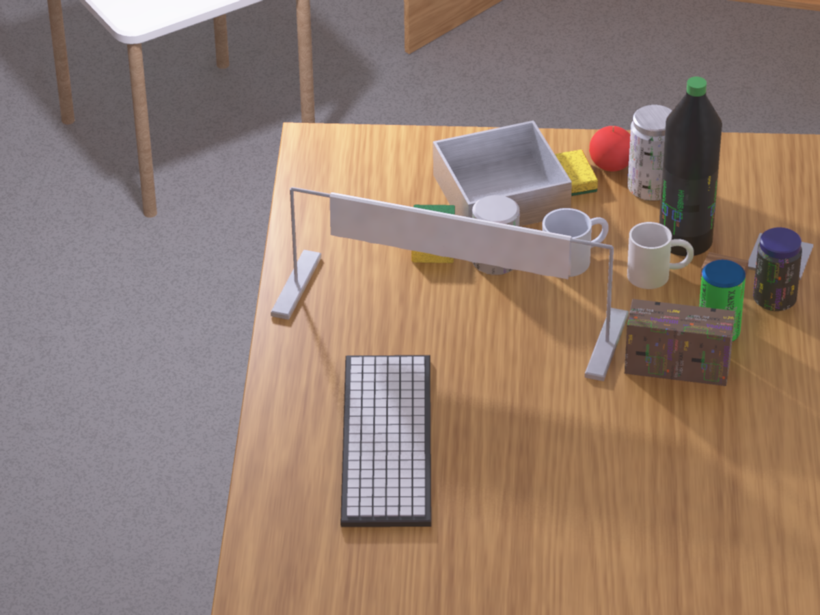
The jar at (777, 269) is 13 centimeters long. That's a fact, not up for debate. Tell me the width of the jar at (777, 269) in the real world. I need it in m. 0.07 m
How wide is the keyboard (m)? 0.13 m wide.
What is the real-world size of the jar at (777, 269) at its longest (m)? 0.13 m, as you mentioned.
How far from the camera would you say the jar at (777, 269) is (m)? The depth is 4.03 m.
